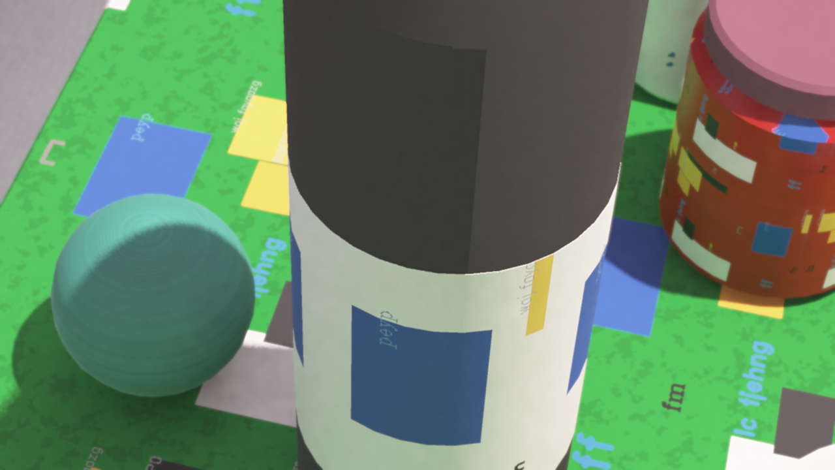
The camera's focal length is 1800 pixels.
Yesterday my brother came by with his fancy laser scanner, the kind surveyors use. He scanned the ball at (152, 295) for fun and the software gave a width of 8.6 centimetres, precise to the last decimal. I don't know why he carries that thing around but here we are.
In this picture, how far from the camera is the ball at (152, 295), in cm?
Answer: 74.4
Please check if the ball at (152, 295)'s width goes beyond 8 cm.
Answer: Yes.
